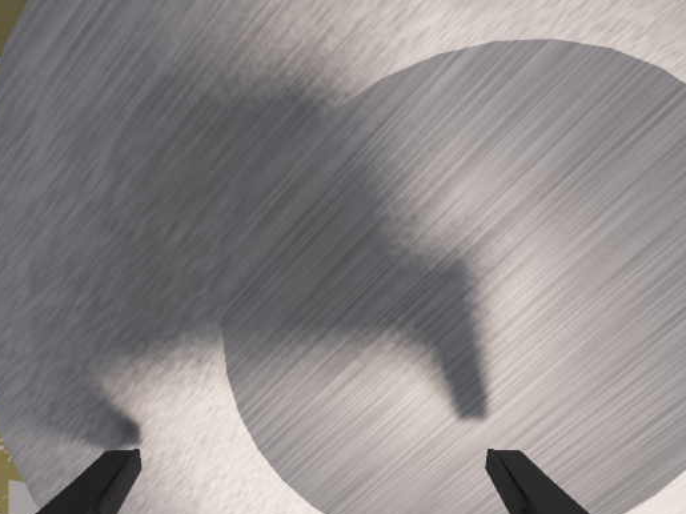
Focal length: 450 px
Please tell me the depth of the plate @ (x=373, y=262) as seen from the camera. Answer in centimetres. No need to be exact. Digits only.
12
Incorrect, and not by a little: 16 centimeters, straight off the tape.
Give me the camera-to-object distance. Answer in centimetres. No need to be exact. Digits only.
16
